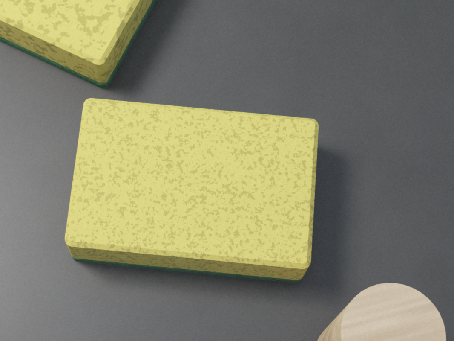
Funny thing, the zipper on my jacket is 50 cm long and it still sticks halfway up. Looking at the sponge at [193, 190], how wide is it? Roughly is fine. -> 8 cm
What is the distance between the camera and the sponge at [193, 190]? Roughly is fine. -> 45 cm
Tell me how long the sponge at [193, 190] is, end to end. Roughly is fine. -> 11 cm
